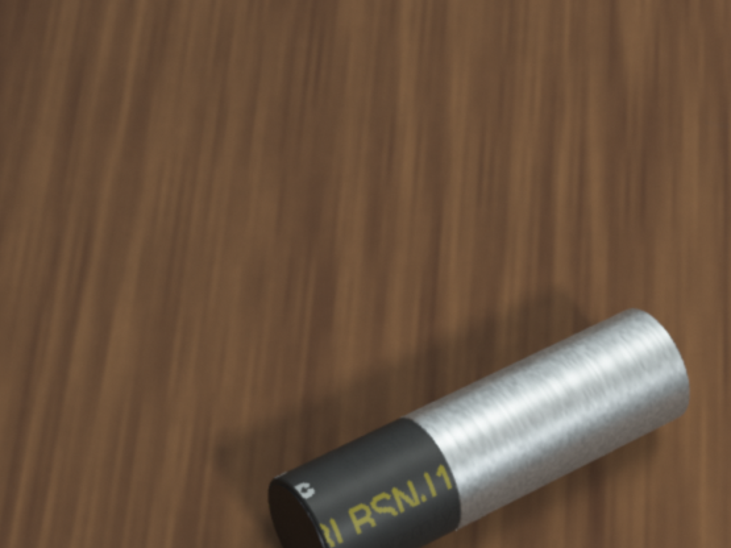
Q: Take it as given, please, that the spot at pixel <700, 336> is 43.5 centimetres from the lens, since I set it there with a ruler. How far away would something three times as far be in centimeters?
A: 130.5 centimetres.
